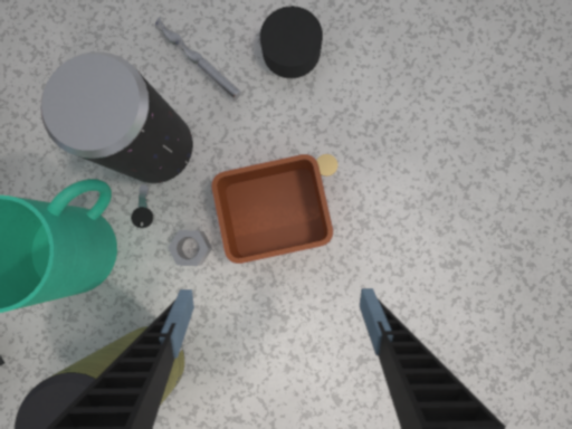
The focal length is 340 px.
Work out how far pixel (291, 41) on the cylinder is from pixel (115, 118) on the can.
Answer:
17.7 centimetres
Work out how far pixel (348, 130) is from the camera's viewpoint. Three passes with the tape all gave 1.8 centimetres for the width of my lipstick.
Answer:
33.2 centimetres
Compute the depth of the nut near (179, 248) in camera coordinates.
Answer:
31.8 centimetres
